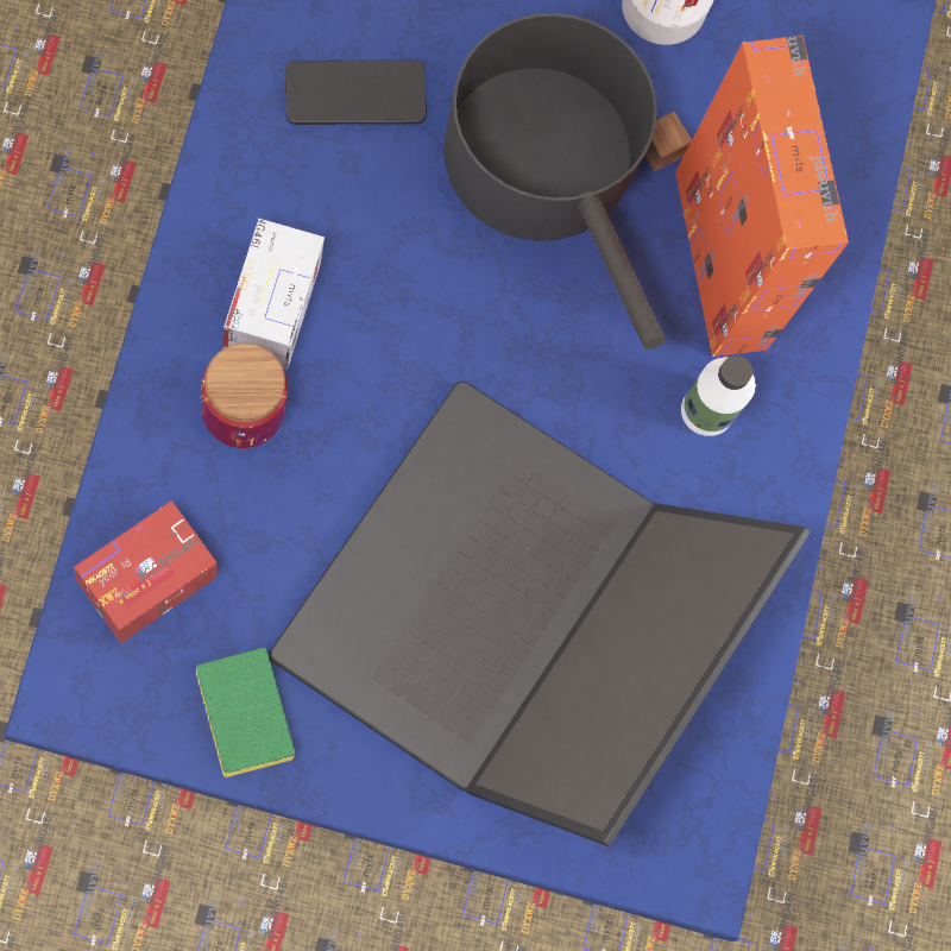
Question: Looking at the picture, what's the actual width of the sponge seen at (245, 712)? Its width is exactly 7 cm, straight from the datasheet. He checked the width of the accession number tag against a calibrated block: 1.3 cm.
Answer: The stated value is 7 cm.

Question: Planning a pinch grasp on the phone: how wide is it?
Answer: 7 cm

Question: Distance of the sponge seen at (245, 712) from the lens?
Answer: That's 216 cm.

